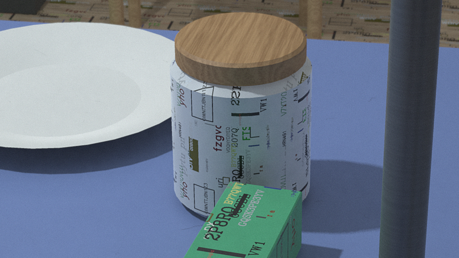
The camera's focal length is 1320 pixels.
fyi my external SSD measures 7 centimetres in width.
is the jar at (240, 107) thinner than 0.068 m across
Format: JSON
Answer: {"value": false}
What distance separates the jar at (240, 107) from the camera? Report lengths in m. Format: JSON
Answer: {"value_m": 0.777}
